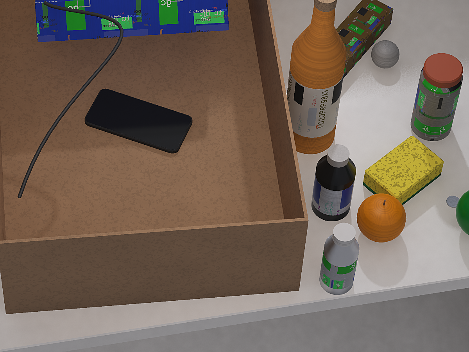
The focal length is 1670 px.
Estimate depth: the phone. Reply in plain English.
About 2.44 m from the camera.
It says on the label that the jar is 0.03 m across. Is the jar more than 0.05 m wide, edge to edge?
nope
